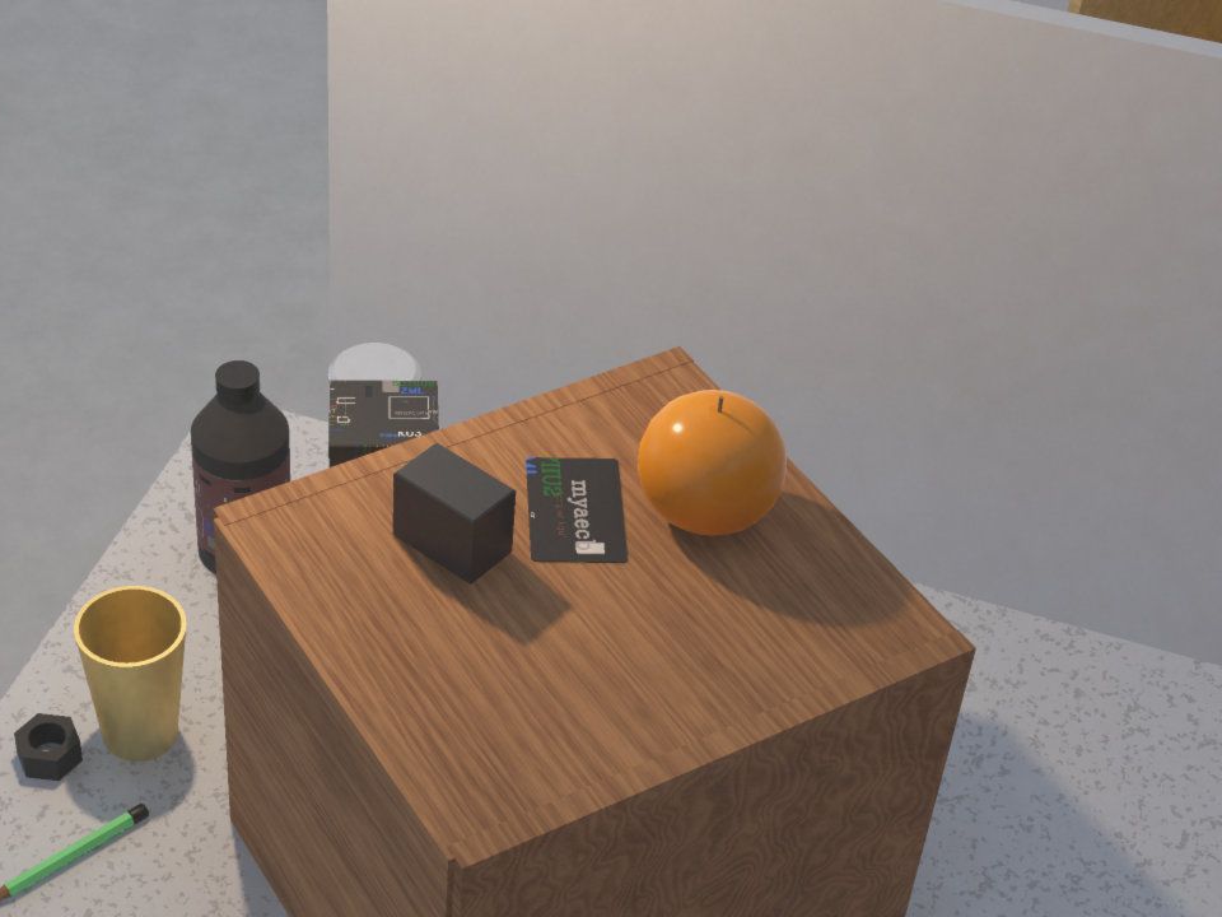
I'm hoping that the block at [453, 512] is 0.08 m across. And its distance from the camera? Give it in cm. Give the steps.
True size ≈ 7.8 cm
Endpoints: (394, 474), (511, 549)
Apparent size = √((511 - 394)² + (549 - 474)²) = 139 px
Focal length ≈ 2300 px
Distance = focal length × true size / apparent size = 2300 × 7.8 / 139 = 129.1 cm
